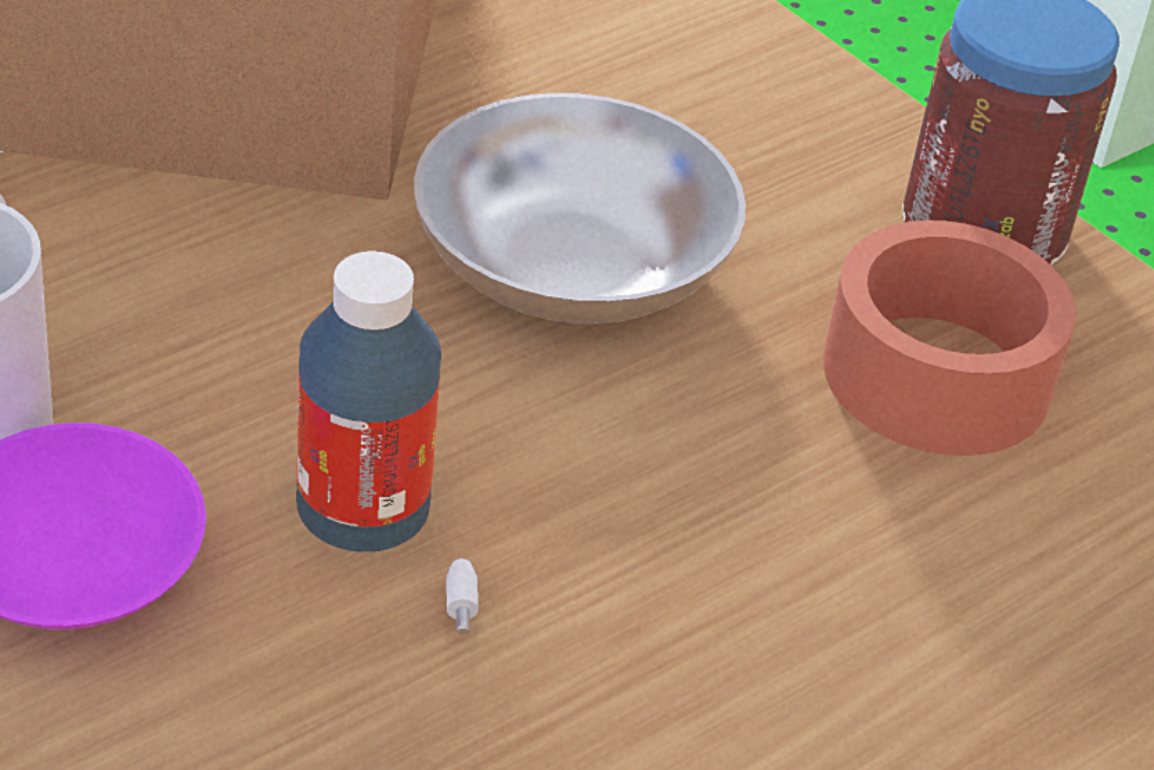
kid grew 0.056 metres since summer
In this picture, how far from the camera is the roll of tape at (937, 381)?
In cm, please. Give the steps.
Actual size ≈ 9.6 cm
Endpoints: (833, 309), (1062, 366)
Size in pixels = sqrt((1062 - 833)^2 + (366 - 309)^2) = 236 px
Focal length ≈ 2260 px
Depth = focal length * actual size / size in pixels = 2260 * 9.6 / 236 = 91.9 cm
